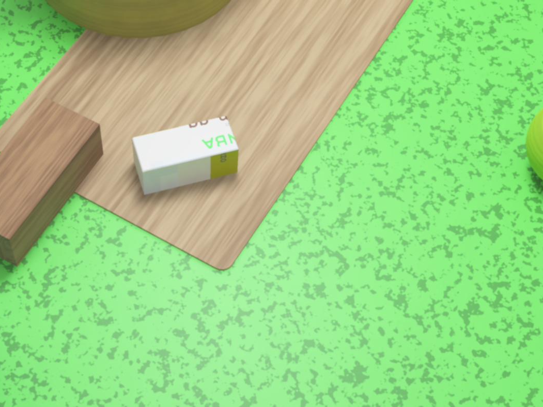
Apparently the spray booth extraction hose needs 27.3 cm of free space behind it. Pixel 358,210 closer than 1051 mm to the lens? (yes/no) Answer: Yes
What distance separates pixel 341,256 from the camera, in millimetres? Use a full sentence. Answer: Pixel 341,256 sits 869 mm from the camera.
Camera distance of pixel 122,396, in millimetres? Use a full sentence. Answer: The distance from the camera to pixel 122,396 is 801 mm.
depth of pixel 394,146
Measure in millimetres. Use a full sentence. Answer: The camera sees pixel 394,146 at a depth of 925 mm.
